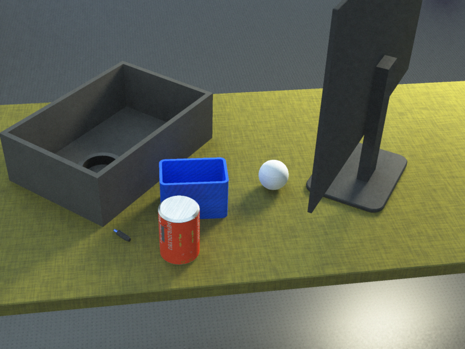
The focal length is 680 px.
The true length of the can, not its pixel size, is 13 centimeters.
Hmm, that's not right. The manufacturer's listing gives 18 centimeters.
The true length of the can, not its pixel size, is 18 centimeters.
